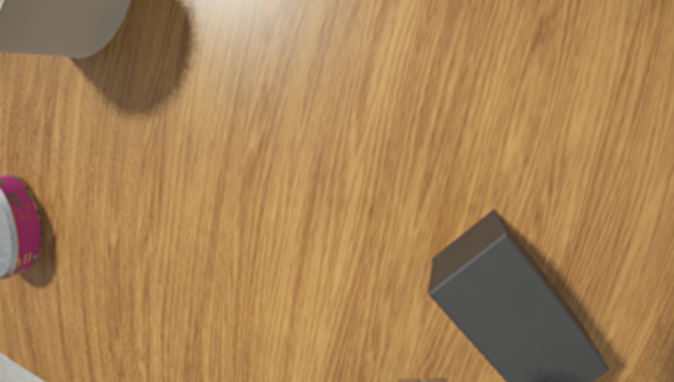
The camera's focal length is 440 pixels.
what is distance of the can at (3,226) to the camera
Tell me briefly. Depth: 28.6 centimetres.
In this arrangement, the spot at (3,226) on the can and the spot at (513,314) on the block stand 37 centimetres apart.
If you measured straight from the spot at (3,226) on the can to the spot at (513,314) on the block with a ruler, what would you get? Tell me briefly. Based on your figure, 37 centimetres.
